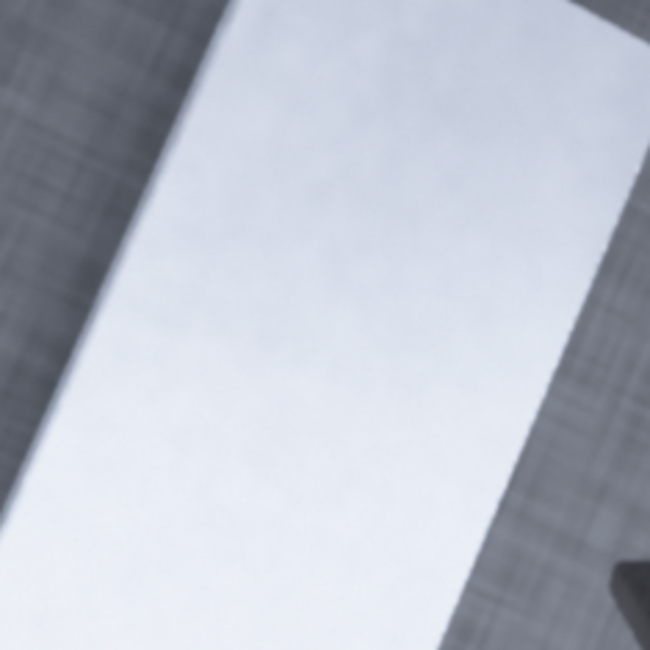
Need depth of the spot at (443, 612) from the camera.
The camera is separated from the spot at (443, 612) by 16.8 cm.
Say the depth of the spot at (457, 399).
Along the camera's viewing axis, the spot at (457, 399) is 17 cm out.
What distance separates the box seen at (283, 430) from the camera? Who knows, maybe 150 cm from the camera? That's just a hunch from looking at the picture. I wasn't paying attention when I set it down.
The box seen at (283, 430) sits 16.3 cm from the camera.
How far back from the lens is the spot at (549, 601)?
Seen from the camera, the spot at (549, 601) lies at a depth of 25.8 cm.
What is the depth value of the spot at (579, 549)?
Measured from the camera, the spot at (579, 549) is 26 cm away.
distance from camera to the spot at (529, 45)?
The spot at (529, 45) has a depth from the camera of 17.6 cm.
